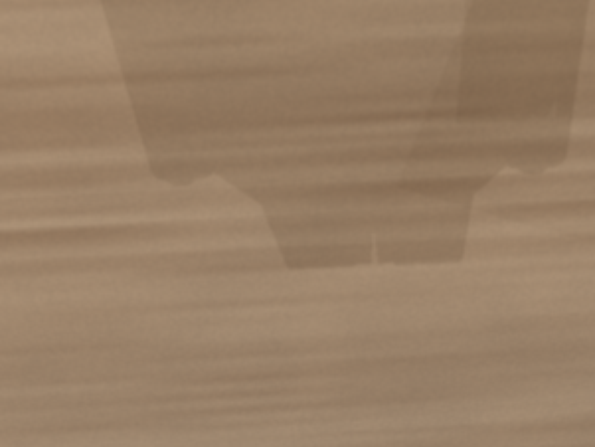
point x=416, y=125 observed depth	4 inches.
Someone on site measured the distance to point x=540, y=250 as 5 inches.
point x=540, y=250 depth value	5 inches.
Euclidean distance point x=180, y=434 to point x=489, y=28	3 inches.
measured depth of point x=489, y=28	4 inches.
